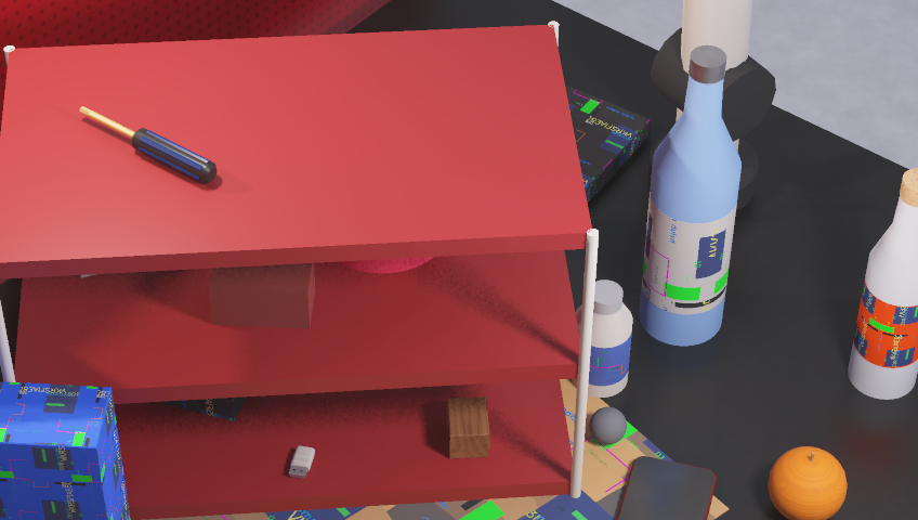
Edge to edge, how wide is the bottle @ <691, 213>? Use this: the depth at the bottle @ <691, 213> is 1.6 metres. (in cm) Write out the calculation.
Depth ≈ 160.0 cm (your figure)
Edges: (649, 190), (736, 200)
Apparent size = √((736 − 649)² + (200 − 190)²) = 88 px
Focal length ≈ 2210 px
True size = depth × apparent size / focal length = 160.0 × 88 / 2210 = 6.4 cm
